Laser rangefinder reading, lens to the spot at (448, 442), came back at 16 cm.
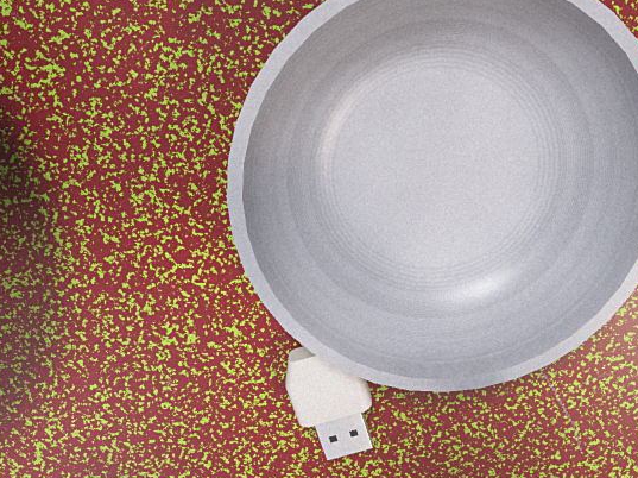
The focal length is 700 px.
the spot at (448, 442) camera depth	16 cm
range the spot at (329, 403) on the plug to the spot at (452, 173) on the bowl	5.4 cm
